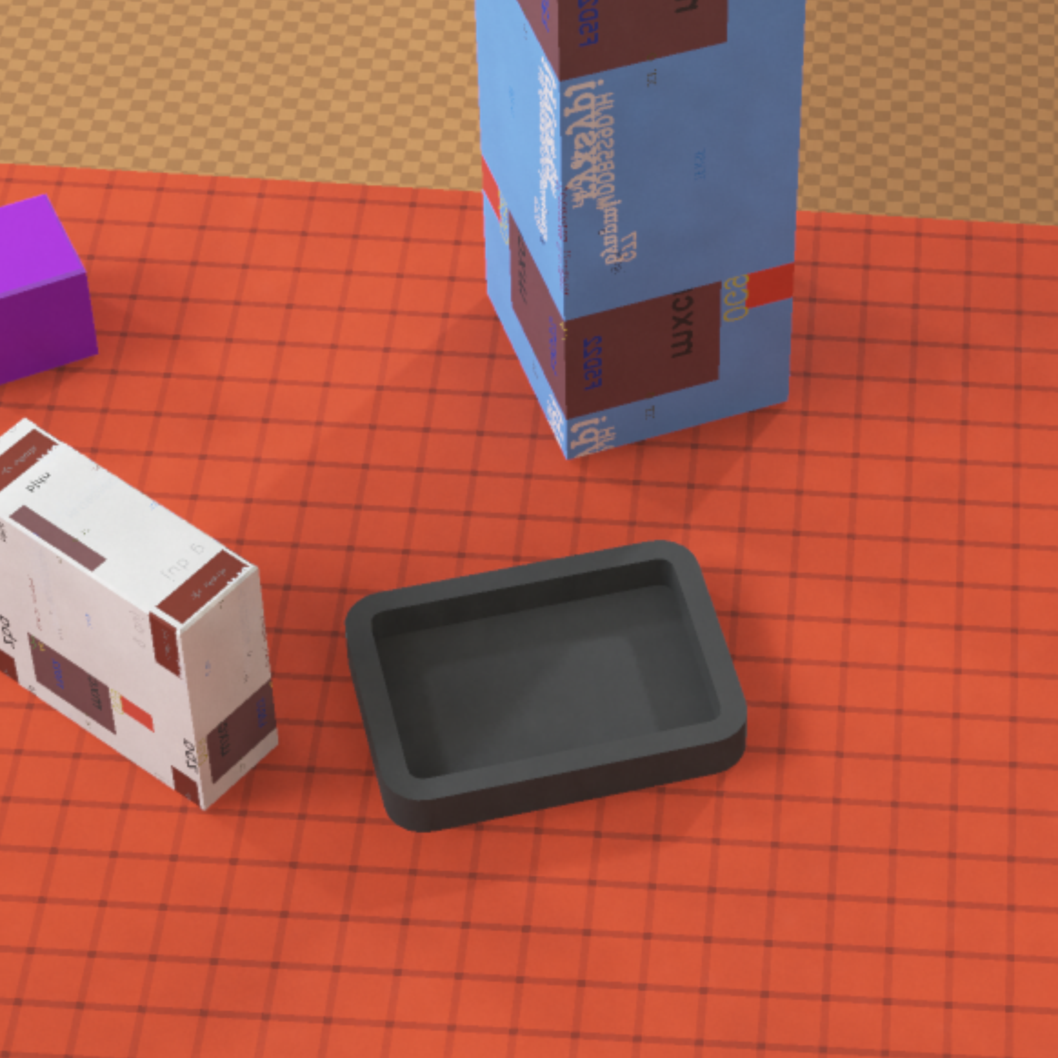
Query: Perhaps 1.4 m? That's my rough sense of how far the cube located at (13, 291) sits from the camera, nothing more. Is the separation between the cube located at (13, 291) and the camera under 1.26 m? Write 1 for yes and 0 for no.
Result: 1
